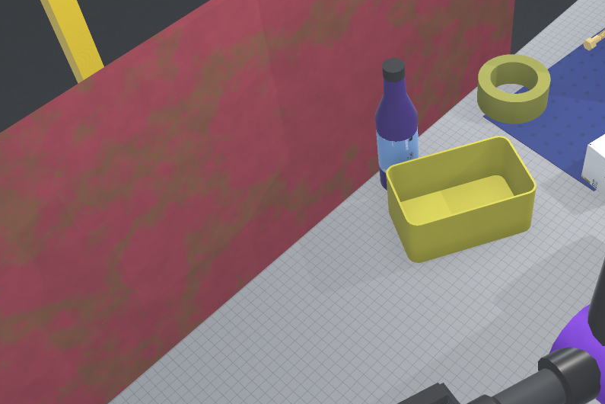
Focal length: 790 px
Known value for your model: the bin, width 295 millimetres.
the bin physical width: 295 millimetres
